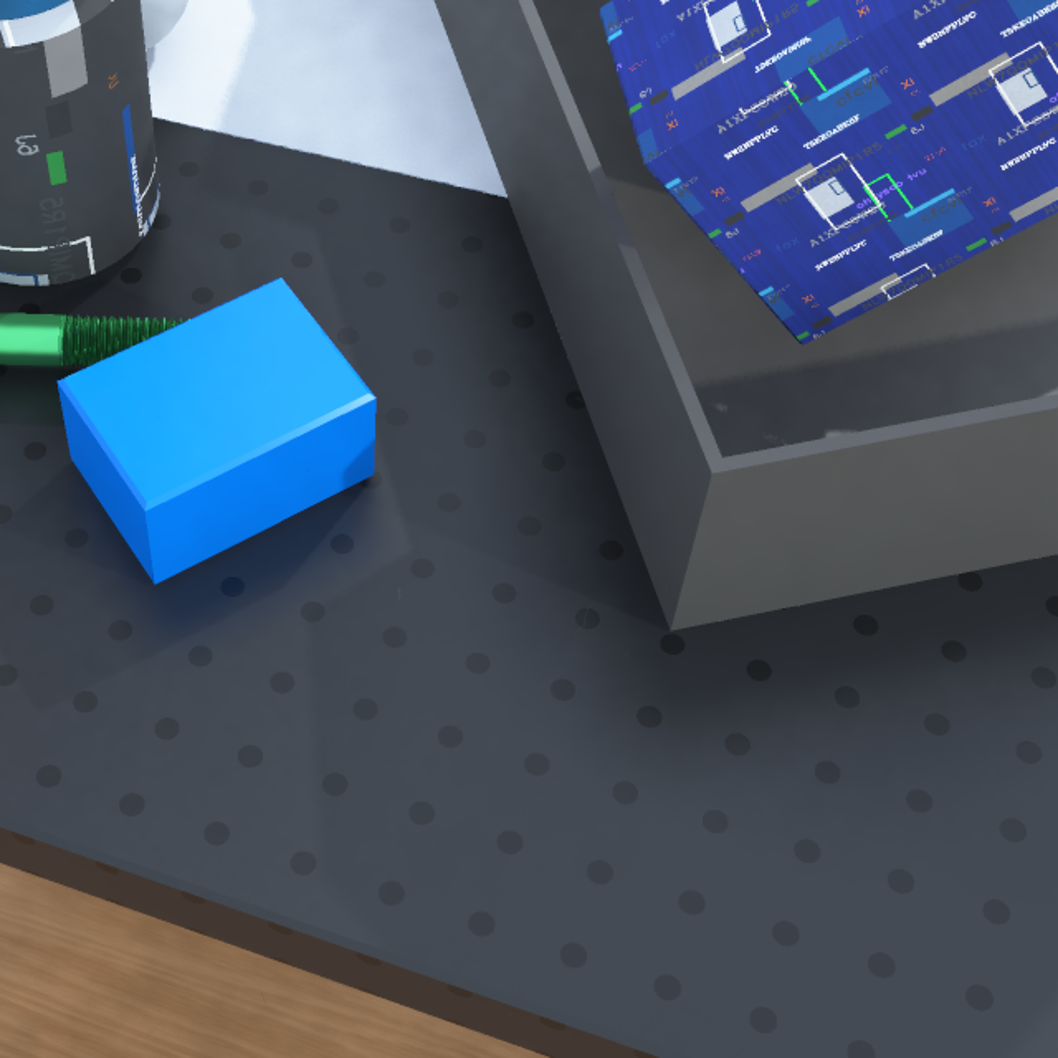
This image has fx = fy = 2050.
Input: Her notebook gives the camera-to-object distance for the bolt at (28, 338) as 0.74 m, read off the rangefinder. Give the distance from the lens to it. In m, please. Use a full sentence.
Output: In camera coordinates, the bolt at (28, 338) has a depth of 0.74m.
